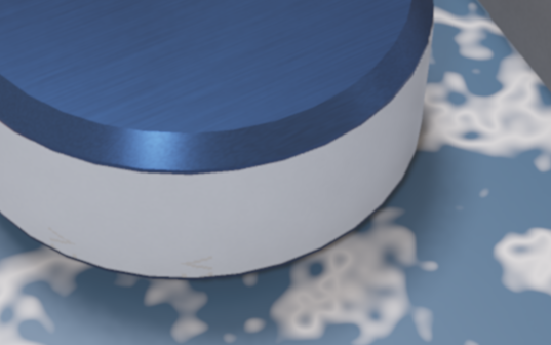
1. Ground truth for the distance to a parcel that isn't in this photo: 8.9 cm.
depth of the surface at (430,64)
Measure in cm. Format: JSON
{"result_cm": 28.4}
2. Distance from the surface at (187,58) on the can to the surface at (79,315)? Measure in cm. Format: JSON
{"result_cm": 4.7}
